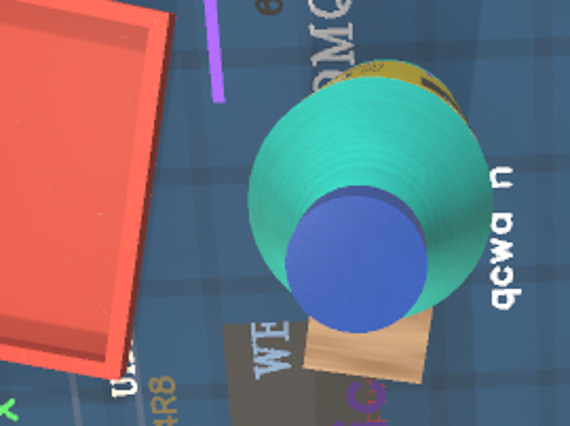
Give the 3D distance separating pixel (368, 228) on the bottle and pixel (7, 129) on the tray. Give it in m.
0.27 m

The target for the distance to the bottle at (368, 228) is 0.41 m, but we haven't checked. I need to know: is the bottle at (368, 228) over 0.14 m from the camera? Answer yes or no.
yes

